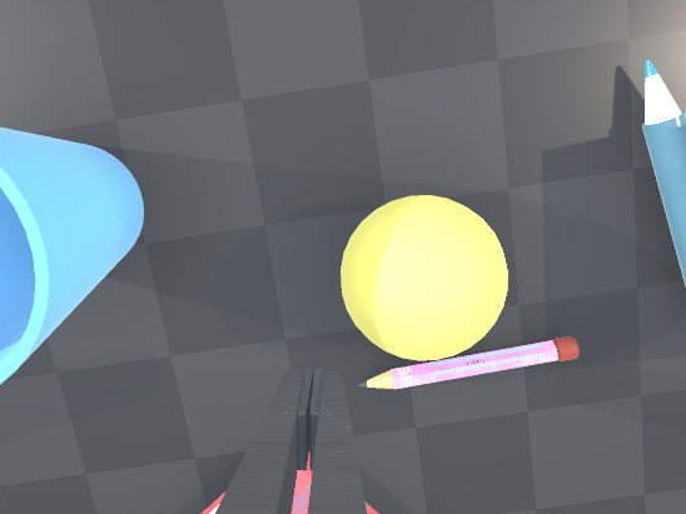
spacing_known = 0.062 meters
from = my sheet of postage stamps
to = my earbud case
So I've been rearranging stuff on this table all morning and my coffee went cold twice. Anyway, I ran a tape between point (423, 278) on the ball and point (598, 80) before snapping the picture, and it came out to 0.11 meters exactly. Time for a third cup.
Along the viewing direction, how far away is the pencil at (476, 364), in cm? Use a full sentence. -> The pencil at (476, 364) is at a depth of 21.6 centimetres.
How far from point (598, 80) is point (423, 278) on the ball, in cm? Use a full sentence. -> The vector from point (423, 278) on the ball to point (598, 80) has a length of 11 centimetres.
